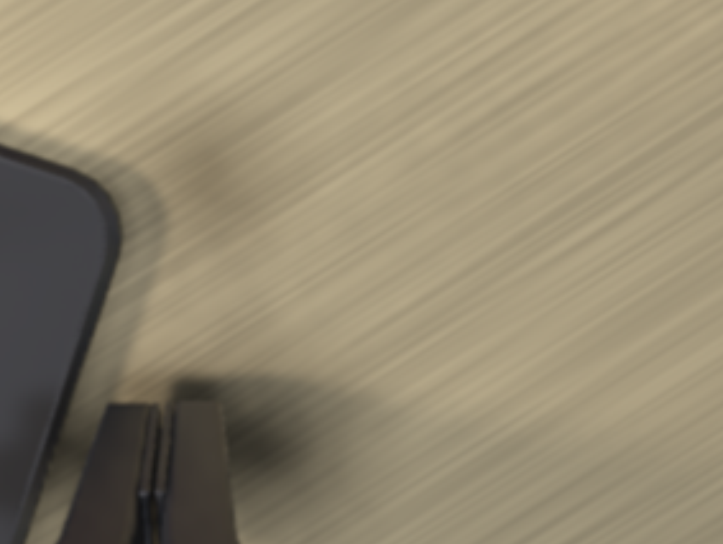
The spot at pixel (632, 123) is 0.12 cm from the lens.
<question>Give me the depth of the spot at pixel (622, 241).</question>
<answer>The spot at pixel (622, 241) sits about 0.125 metres away.</answer>
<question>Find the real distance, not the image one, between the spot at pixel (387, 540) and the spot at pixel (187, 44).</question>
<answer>Close to 0.083 metres.</answer>
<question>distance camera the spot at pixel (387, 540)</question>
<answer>Maybe 0.124 metres.</answer>
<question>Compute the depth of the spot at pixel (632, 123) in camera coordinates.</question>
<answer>It looks closer to 0.123 metres, so I'd double-check that 0.12 cm.</answer>
